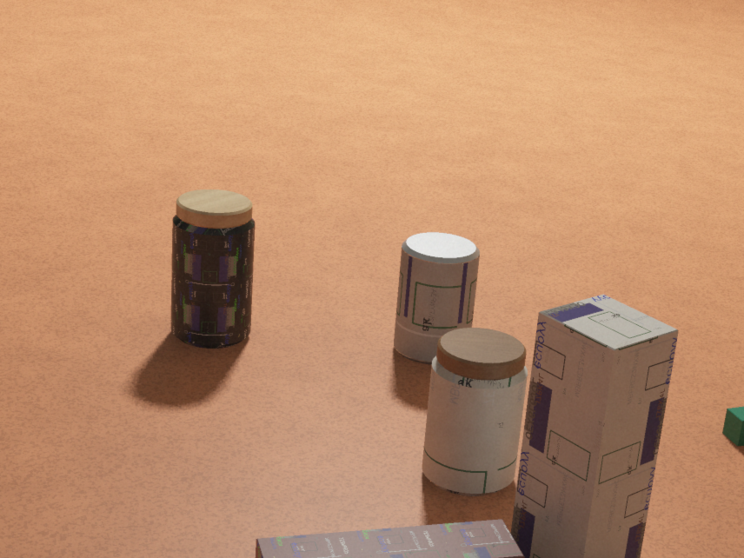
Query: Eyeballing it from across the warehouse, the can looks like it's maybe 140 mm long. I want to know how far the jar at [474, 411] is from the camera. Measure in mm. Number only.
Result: 1143
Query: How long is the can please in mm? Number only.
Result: 125
